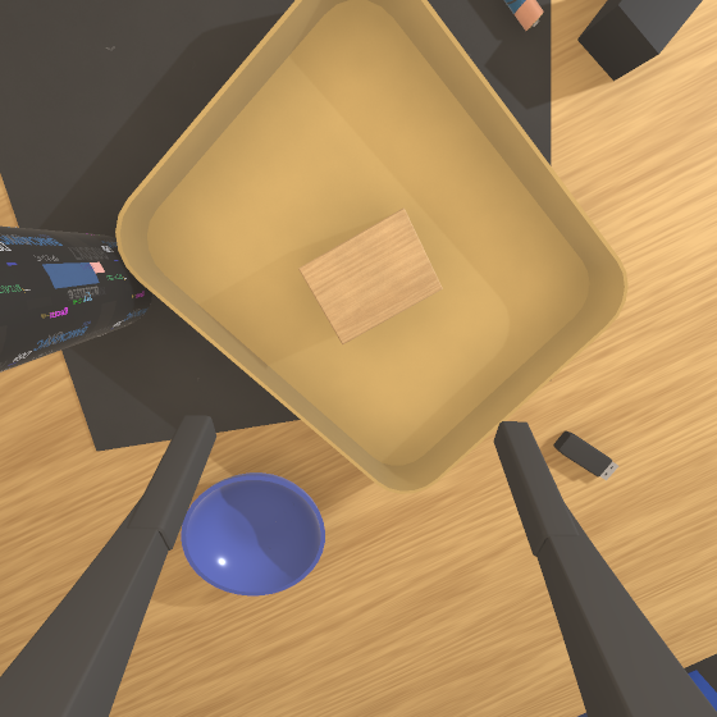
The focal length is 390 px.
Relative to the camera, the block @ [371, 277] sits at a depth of 8.2 in.
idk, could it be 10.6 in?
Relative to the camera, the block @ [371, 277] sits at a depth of 8.2 in.
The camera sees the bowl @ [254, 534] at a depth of 11 in.
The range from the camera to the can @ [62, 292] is 5.9 in.
